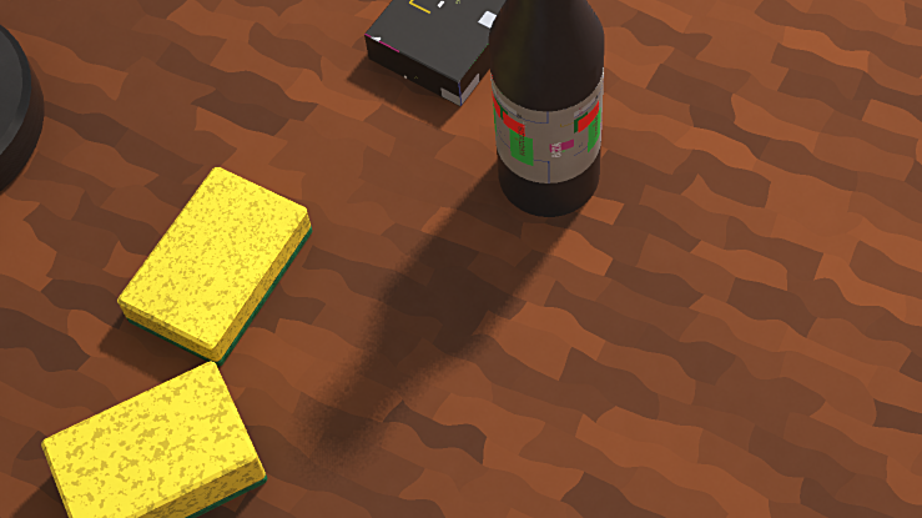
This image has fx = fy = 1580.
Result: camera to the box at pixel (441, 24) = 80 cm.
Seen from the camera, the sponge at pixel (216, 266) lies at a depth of 72.7 cm.
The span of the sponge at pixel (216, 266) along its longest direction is 8.3 cm.
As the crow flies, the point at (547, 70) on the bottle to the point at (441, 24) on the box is 14.9 cm.
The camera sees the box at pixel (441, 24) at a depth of 80 cm.
